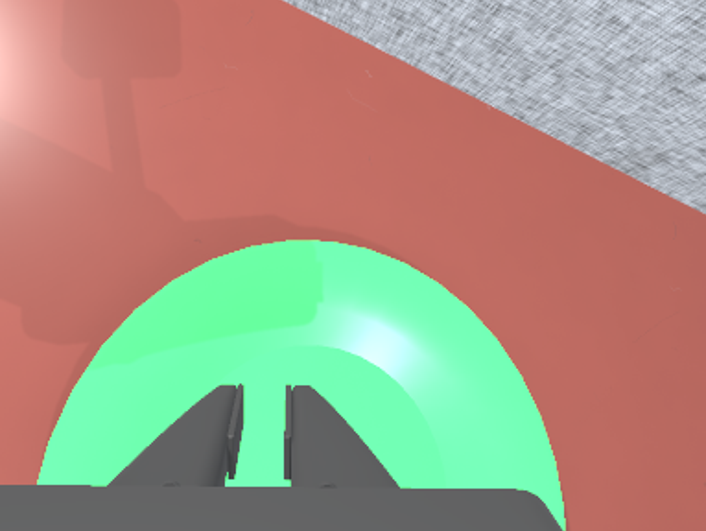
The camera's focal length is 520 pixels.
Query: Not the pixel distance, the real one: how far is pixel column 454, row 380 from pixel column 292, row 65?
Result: 20.3 cm.
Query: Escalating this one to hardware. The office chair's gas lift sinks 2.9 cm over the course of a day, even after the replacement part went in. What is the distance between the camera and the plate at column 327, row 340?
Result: 27.2 cm.
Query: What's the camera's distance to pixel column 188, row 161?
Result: 27.2 cm.
